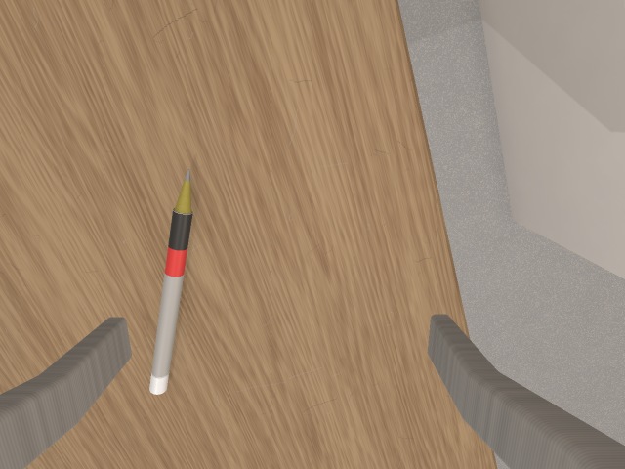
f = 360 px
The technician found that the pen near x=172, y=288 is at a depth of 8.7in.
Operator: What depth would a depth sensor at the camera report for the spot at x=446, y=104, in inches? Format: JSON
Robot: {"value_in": 37.1}
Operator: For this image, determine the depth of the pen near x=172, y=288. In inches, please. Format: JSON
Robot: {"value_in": 8.7}
